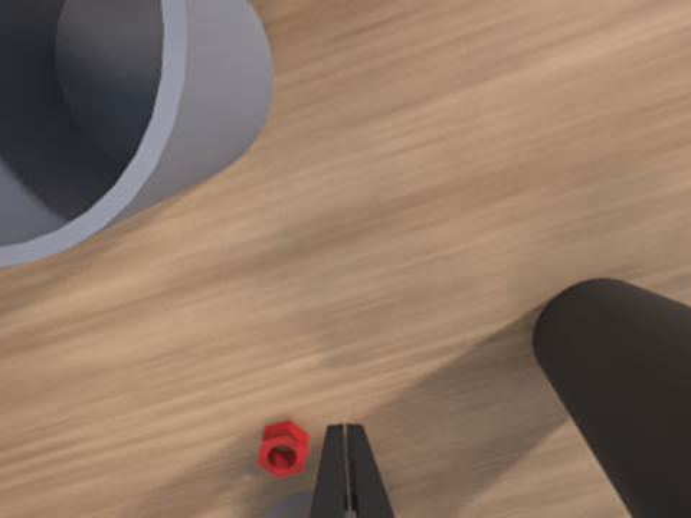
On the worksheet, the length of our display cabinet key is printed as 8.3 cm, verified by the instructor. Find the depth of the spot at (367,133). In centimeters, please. 15.2
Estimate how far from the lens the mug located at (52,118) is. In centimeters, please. 13.1
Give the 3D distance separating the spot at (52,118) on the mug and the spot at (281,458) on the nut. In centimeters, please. 15.3
